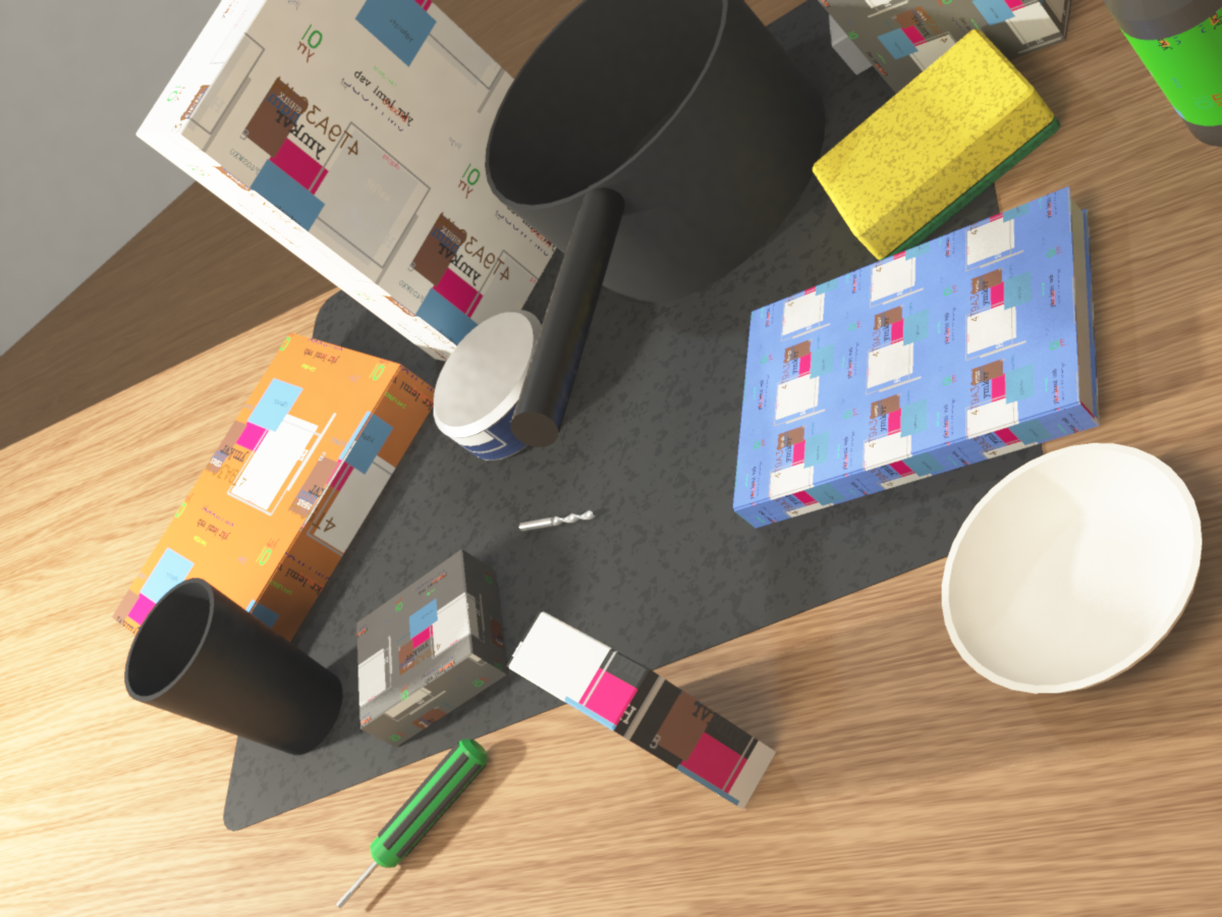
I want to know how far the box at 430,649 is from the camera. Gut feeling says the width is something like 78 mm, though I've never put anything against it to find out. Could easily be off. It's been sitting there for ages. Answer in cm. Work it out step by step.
Actual size ≈ 8.7 cm
Endpoints: (360, 694), (497, 603)
Apparent size = √((497 - 360)² + (694 - 603)²) = 164 px
Focal length ≈ 1590 px
Distance = focal length · actual size / apparent size = 1590 · 8.7 / 164 = 84.3 cm
